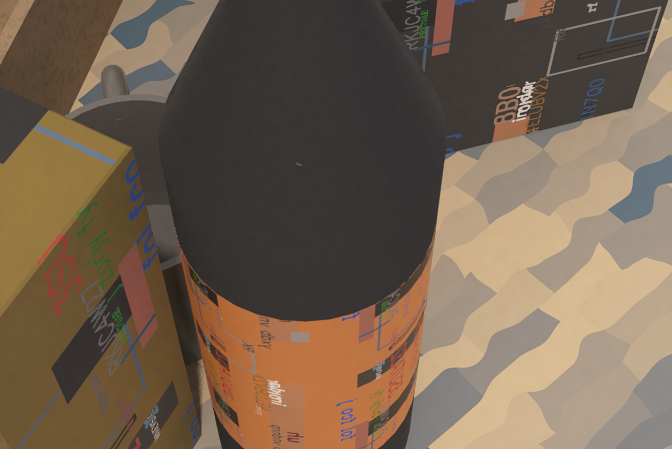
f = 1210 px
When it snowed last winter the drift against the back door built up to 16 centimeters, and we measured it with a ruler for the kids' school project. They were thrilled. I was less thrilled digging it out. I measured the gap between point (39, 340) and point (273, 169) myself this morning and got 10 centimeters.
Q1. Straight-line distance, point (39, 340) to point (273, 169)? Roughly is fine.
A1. 10 centimeters

